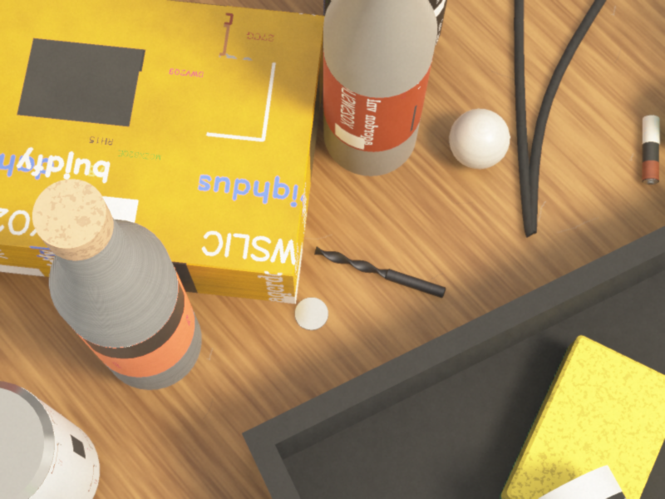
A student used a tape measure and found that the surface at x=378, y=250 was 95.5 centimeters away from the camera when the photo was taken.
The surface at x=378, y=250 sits 95.5 centimeters from the camera.
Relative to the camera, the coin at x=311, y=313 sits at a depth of 93.5 centimeters.
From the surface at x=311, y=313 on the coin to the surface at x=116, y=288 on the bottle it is 26.6 centimeters.
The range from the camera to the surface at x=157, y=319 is 75 centimeters.
